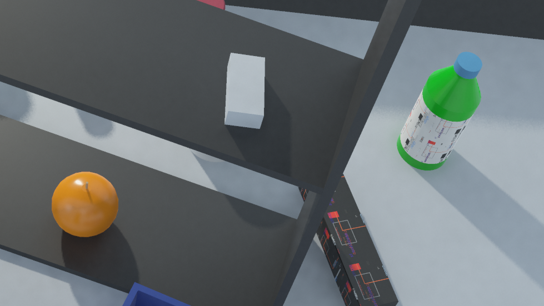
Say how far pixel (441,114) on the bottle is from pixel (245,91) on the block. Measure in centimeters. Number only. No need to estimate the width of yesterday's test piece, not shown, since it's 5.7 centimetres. 38
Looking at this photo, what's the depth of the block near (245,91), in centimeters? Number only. 83.5
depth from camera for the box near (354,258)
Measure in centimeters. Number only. 109.2
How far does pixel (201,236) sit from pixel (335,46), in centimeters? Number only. 36.9
